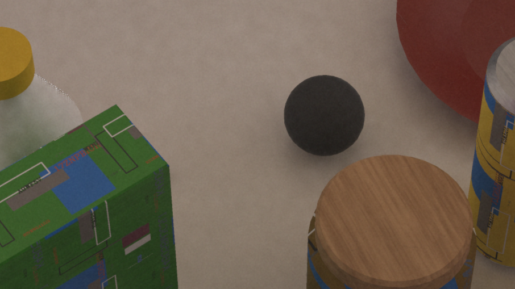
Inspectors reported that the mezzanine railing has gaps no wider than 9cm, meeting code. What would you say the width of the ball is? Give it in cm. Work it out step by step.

Depth ≈ 100.1 cm
Endpoints: (295, 87), (352, 144)
Span in the image = √((352 - 295)² + (144 - 87)²) = 81 px
Focal length ≈ 1920 px
Physical span = depth × span in the image / focal length = 100.1 × 81 / 1920 = 4.2 cm
